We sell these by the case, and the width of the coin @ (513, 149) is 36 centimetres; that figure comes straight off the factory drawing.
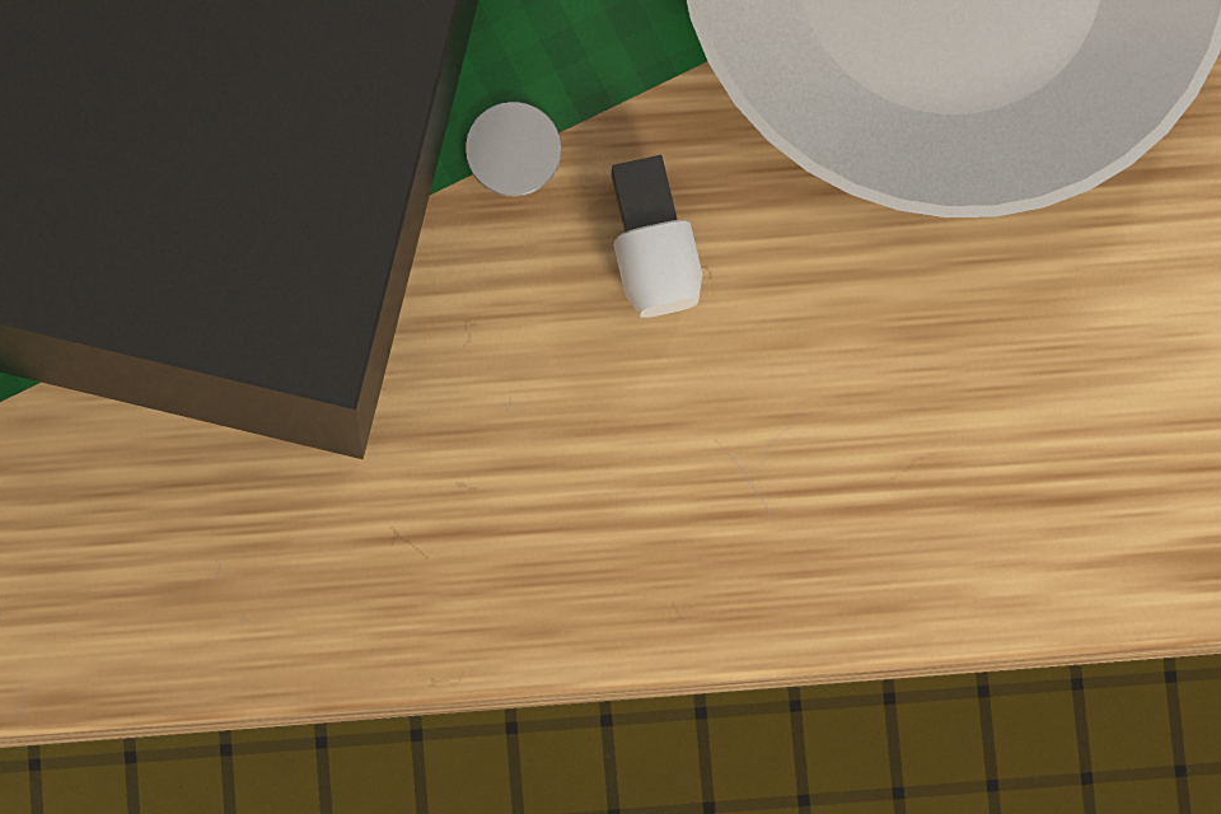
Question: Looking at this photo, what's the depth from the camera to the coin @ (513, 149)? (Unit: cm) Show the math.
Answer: 36 centimetres can't be right, so I'll go by the picture.
True size ≈ 2.4 cm
Edges: (466, 149), (560, 149)
Size in the image = 560 - 466 = 94 px
Focal length ≈ 3850 px
Distance from the camera = focal length * true size / size in the image = 3850 * 2.4 / 94 = 98.3 cm
